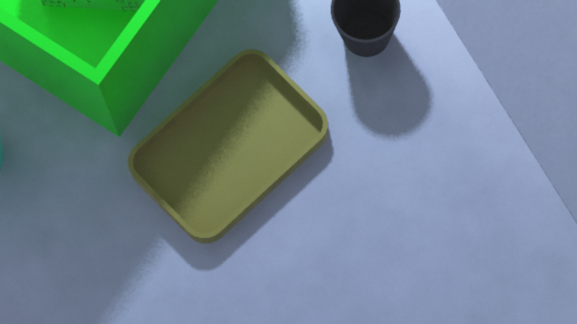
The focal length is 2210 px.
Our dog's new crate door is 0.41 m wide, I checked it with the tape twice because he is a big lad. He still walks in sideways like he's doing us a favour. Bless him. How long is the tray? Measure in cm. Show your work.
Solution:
Distance from the camera: about 233.8 cm
Edges: (161, 207), (296, 83)
Span in the image = sqrt((296 - 161)^2 + (207 - 83)^2) = 183 px
Actual span = distance from the camera * span in the image / focal length = 233.8 * 183 / 2210 = 19.4 cm
